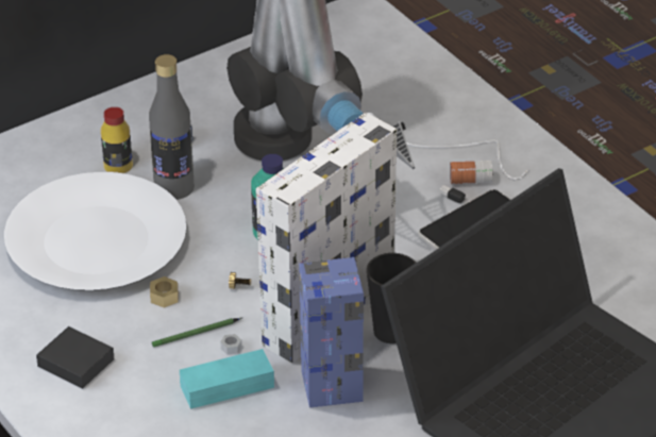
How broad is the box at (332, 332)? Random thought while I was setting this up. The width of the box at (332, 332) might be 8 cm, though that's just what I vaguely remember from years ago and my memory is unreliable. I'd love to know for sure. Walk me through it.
Distance from the camera ~ 299.3 cm
Opposite edges: (301, 332), (363, 332)
Size in the image = 363 - 301 = 62 px
Focal length ~ 2300 px
Physical size = distance from the camera * size in the image / focal length = 299.3 * 62 / 2300 = 8.1 cm
